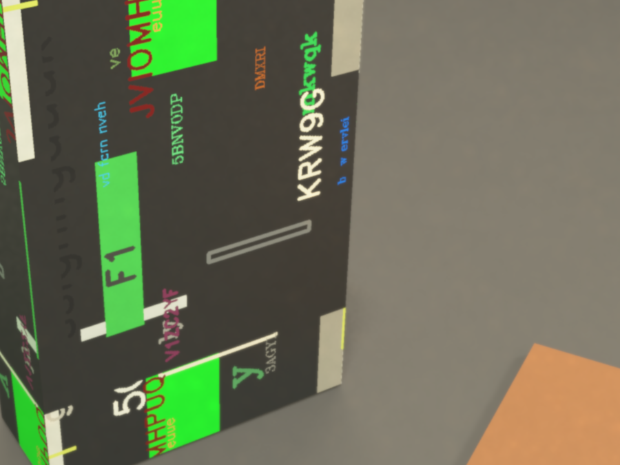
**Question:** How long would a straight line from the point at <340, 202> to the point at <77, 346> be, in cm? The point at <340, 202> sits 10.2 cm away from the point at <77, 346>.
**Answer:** 10.2 cm

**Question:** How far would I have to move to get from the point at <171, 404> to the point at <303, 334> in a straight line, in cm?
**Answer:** 5.4 cm

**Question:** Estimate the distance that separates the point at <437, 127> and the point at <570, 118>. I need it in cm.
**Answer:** 7.1 cm

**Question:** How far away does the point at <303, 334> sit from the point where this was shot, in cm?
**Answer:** 45.9 cm

